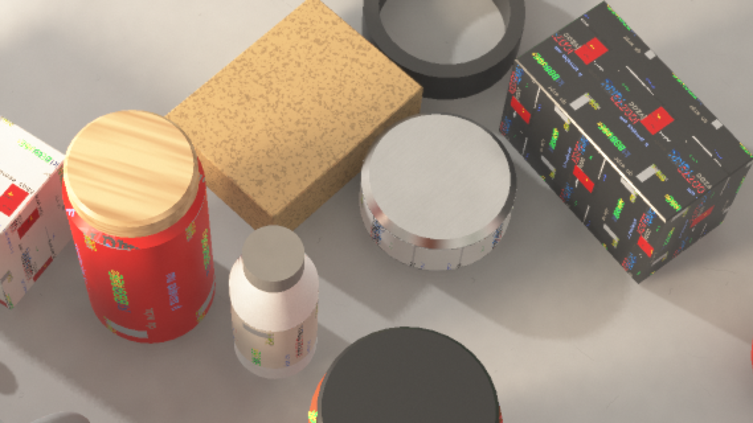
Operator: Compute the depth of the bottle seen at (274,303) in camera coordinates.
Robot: Maybe 82.8cm.
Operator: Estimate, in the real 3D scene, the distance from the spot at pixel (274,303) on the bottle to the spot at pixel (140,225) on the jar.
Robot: The distance is about 8.1cm.
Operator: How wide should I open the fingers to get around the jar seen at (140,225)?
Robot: Something like 6.5cm.
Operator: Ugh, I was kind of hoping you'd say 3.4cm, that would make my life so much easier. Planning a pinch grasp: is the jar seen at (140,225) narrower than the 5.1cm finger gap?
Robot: no
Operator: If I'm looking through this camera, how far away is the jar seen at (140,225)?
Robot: 78.4cm.
